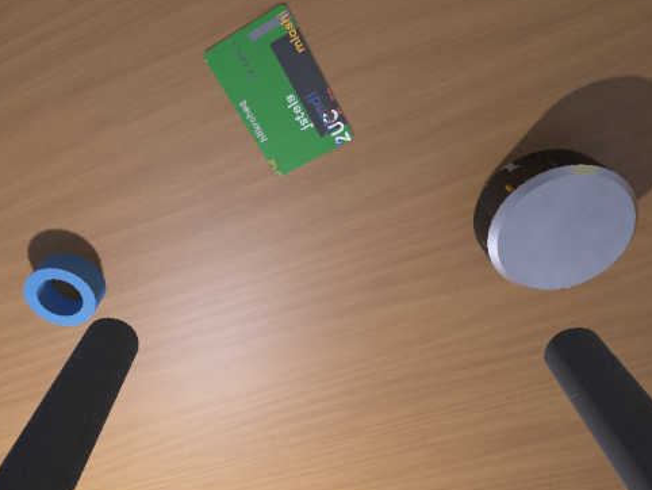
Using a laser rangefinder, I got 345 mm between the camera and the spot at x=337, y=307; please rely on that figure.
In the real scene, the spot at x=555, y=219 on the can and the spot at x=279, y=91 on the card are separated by 176 mm, point to point.
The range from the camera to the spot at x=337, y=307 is 345 mm.
